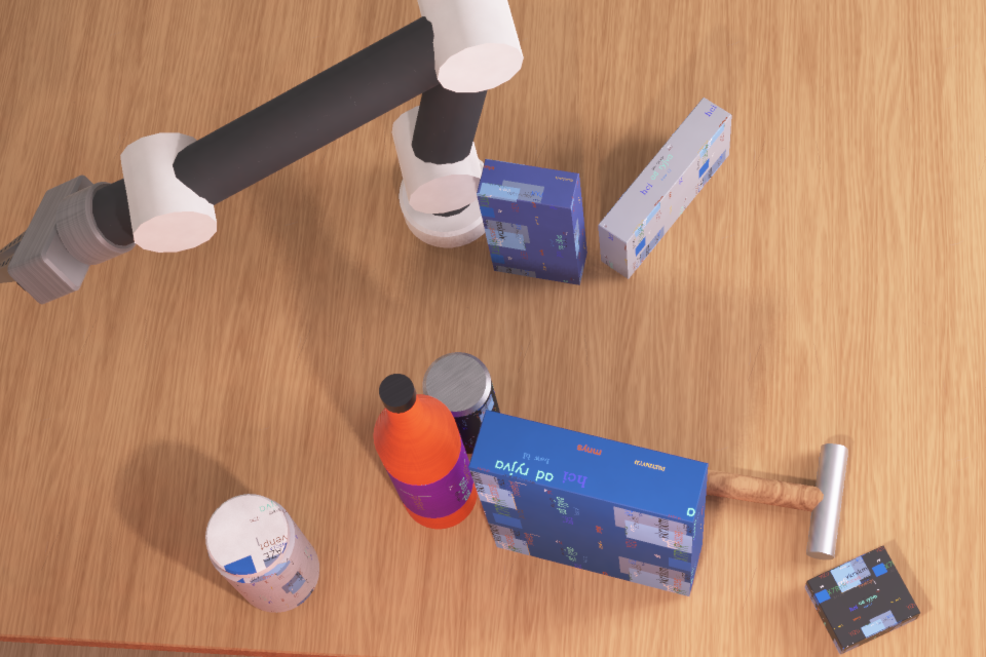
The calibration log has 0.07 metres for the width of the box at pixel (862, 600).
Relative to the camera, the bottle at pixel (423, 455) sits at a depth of 1.26 metres.
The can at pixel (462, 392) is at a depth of 1.34 metres.
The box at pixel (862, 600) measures 0.07 metres across.
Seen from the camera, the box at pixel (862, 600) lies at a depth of 1.33 metres.
